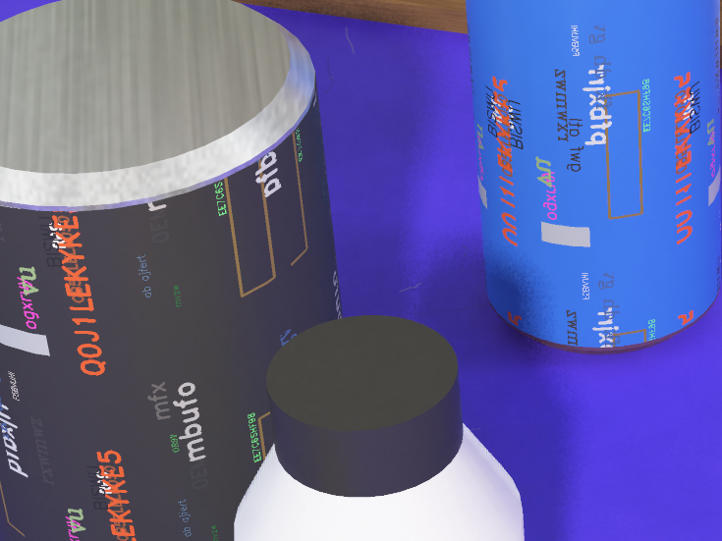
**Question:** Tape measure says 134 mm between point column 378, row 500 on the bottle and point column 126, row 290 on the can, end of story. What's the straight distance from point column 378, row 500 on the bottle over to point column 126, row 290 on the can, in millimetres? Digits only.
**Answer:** 134

